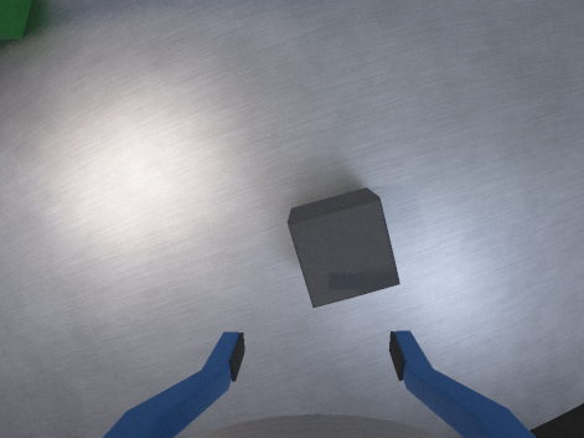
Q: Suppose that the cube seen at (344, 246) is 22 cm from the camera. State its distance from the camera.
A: 22 cm
